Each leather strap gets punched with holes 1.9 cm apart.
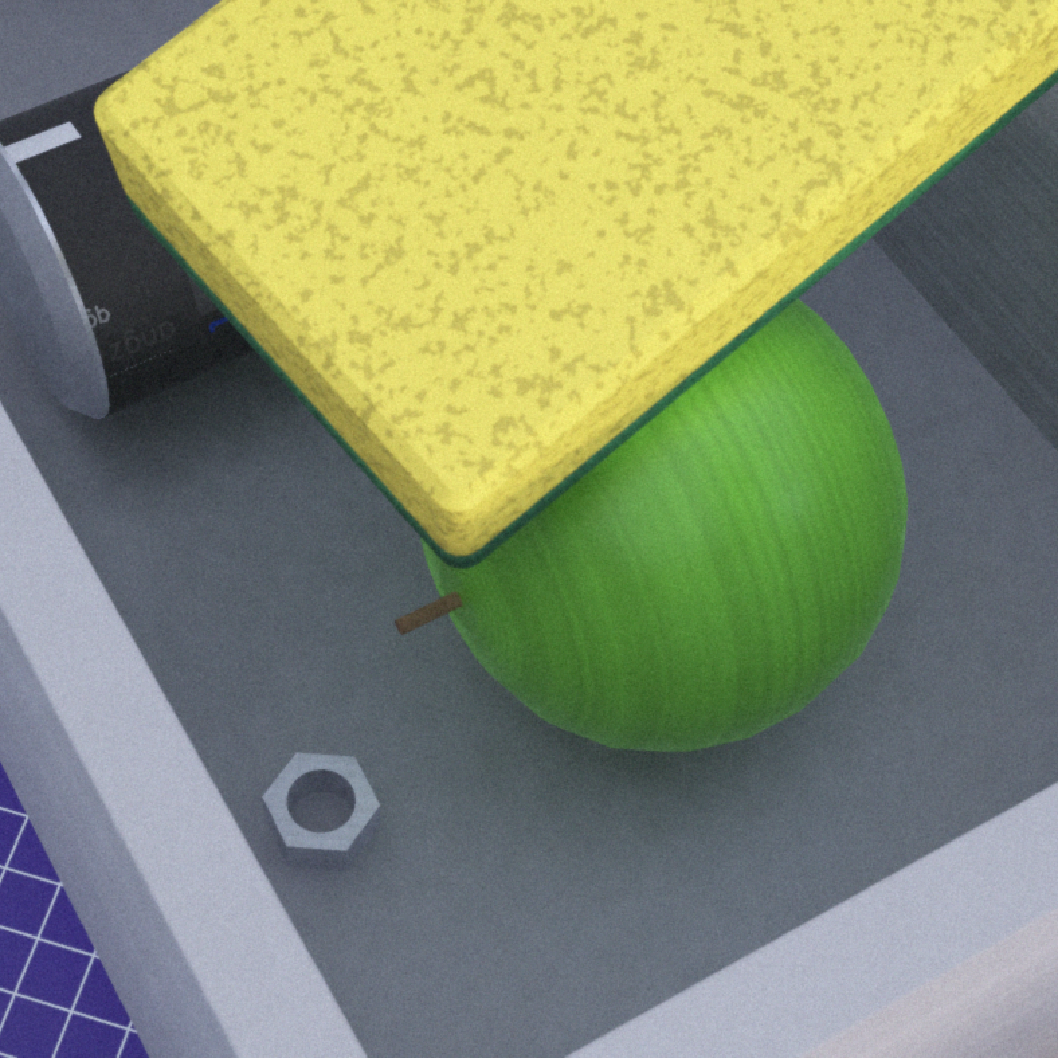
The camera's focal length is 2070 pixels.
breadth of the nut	1.8 cm
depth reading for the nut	33 cm
